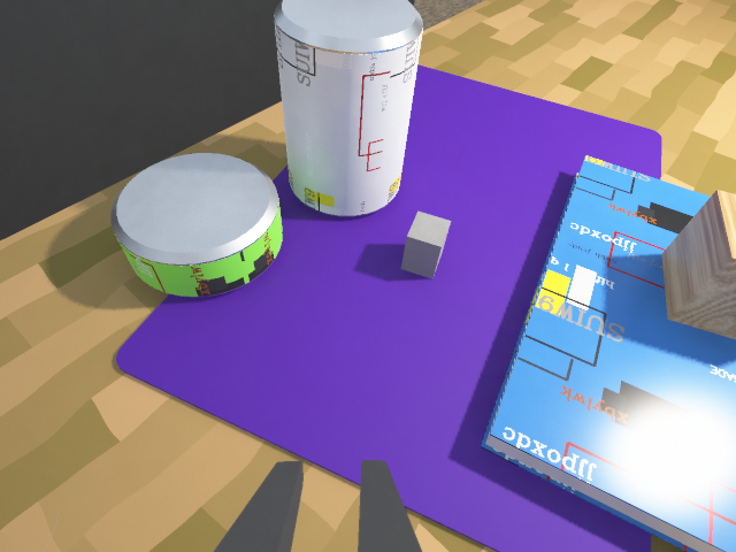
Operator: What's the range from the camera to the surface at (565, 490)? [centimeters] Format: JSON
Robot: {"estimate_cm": 19.3}
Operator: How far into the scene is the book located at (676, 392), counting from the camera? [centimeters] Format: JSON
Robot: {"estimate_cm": 20.6}
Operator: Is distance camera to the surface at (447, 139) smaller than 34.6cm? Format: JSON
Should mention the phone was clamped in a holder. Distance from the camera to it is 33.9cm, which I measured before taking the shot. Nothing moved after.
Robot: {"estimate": true}
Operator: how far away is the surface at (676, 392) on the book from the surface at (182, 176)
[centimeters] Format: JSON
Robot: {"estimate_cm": 26.3}
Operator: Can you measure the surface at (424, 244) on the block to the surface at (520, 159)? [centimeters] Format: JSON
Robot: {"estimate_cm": 14.2}
